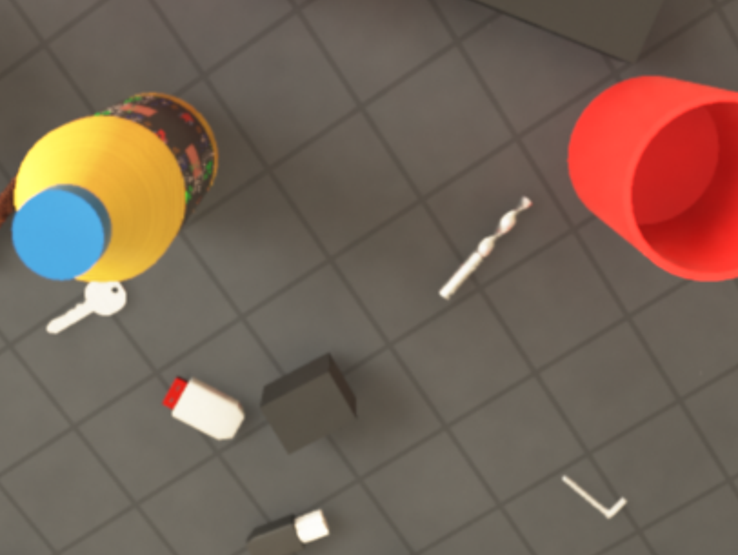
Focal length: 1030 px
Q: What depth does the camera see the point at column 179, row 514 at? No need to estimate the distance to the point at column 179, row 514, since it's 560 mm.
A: No need to estimate: it's 560 mm.
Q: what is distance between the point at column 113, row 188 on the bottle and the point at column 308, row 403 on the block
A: 193 mm
